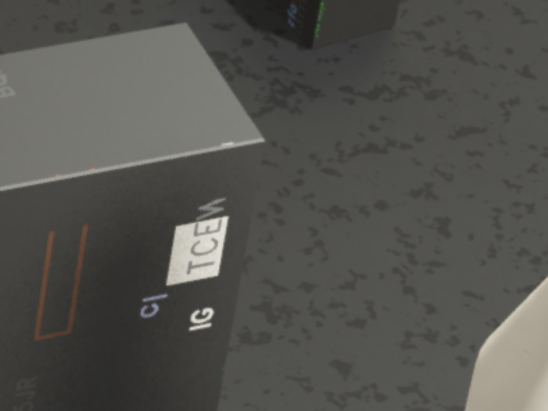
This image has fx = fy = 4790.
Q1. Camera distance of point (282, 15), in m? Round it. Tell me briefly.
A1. The camera sees point (282, 15) at a depth of 1.8 meters.

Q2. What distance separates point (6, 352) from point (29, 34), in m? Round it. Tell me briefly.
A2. Going straight from point (6, 352) to point (29, 34) covers 0.3 meters.

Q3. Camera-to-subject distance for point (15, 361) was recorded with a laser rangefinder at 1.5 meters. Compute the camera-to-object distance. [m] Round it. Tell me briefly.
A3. Along the camera's viewing axis, point (15, 361) is 1.5 meters out.

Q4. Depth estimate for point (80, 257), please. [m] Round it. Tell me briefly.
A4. Along the camera's viewing axis, point (80, 257) is 1.5 meters out.

